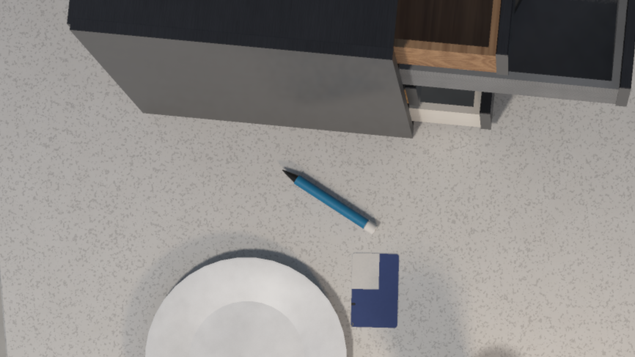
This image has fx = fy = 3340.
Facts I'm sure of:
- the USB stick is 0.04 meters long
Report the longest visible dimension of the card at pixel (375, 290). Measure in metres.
0.09

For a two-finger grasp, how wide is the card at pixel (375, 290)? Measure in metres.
0.05

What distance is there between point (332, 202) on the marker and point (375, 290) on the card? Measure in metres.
0.11

